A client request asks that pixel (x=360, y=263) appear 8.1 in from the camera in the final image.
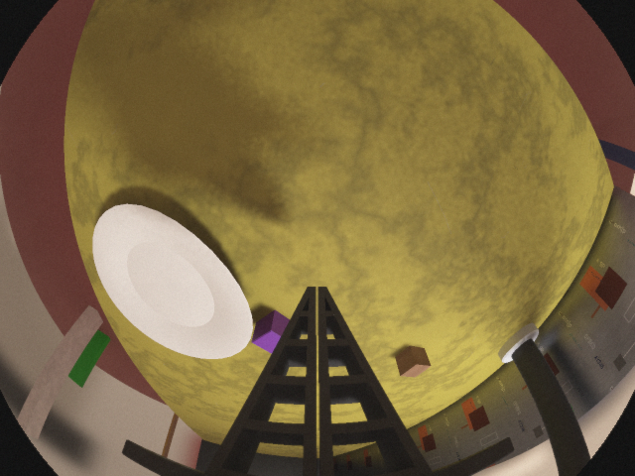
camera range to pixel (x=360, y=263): 6.2 in
